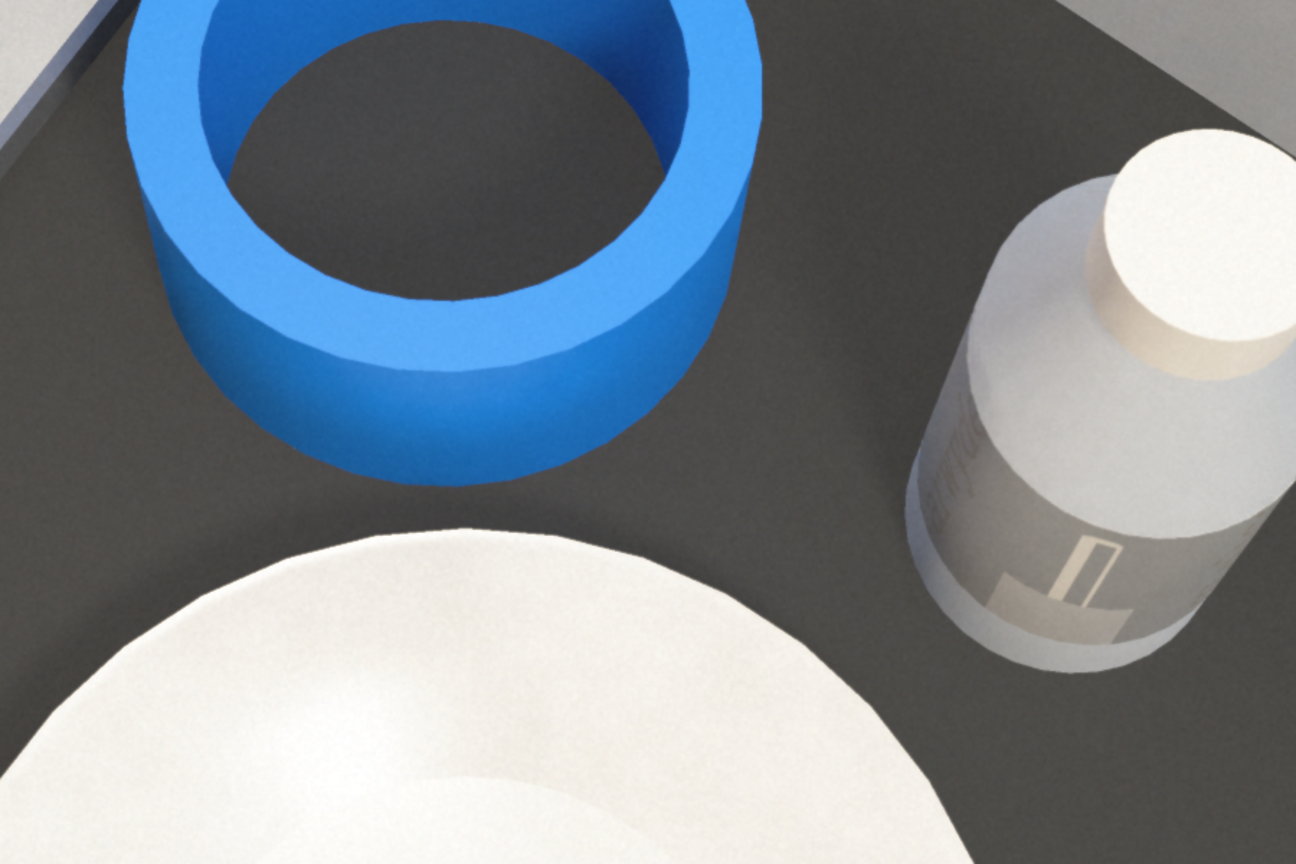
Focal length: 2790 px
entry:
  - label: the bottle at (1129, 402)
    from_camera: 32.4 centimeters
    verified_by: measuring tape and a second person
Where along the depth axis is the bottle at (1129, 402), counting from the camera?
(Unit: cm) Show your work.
Distance from the camera ≈ 32.4 cm (your figure)
No estimate is needed, so the answer is 32.4 cm.
